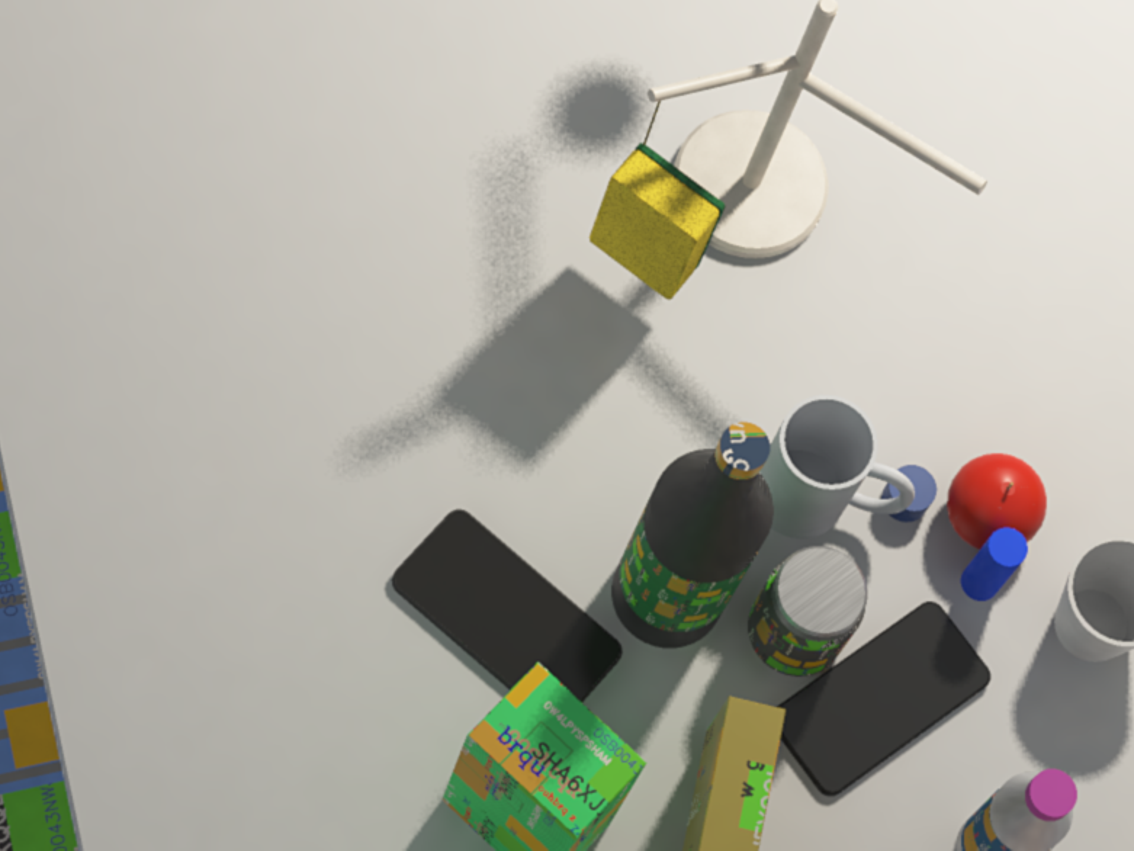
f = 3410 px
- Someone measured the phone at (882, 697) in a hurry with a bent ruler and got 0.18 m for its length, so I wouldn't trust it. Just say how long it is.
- 0.14 m
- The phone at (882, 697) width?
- 0.07 m
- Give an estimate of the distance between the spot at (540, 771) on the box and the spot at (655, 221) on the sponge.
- 0.38 m
